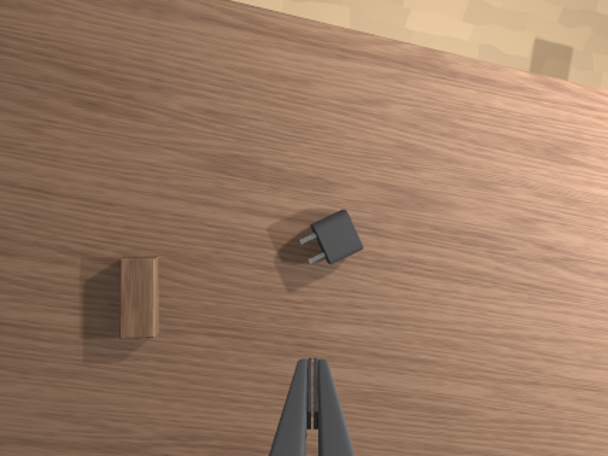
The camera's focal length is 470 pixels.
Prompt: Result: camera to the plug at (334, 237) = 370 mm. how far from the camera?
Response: 370 mm.

